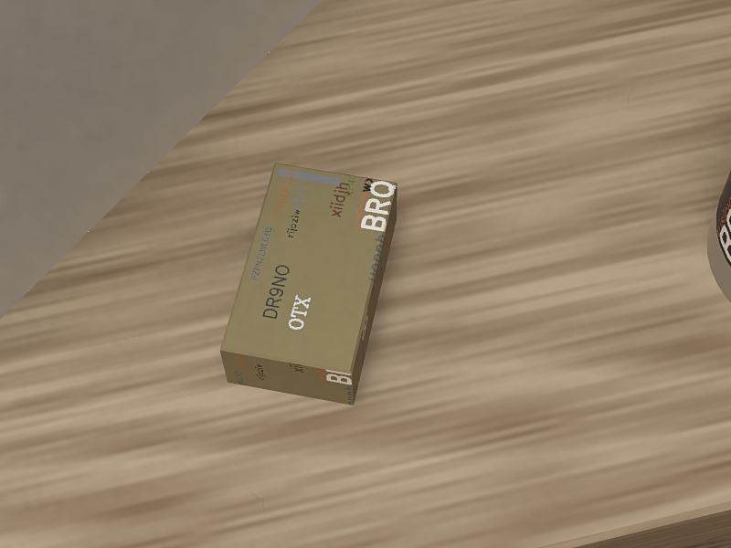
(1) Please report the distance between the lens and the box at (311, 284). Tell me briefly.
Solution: It's 41.9 centimetres away.
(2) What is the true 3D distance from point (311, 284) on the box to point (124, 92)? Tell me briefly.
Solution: It comes to 8.8 centimetres.
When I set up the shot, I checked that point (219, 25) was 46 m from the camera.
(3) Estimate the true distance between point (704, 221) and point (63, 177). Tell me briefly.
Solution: 21.7 centimetres or so.
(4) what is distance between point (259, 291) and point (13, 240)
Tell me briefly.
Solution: It comes to 8.1 centimetres.
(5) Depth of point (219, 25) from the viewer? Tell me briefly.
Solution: 46 m can't be right. It looks like about 45.8 centimetres.
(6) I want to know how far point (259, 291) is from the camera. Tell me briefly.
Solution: It's about 41.8 centimetres away.
